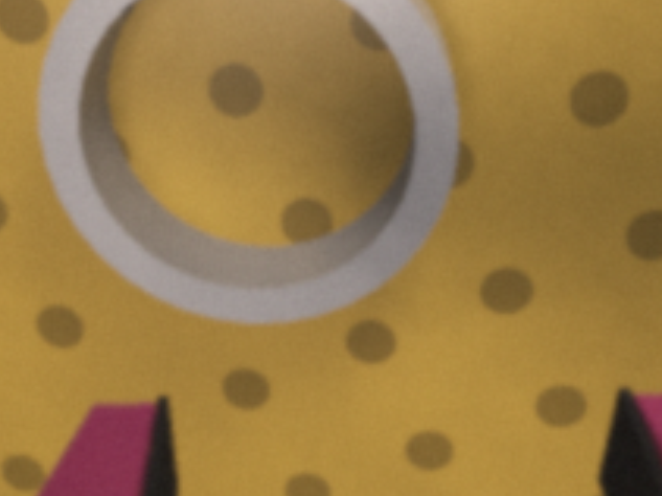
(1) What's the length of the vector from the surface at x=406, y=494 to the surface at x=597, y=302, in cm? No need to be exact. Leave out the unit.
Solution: 8
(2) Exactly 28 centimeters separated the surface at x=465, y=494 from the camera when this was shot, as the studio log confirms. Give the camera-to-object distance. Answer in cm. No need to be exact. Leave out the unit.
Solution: 28
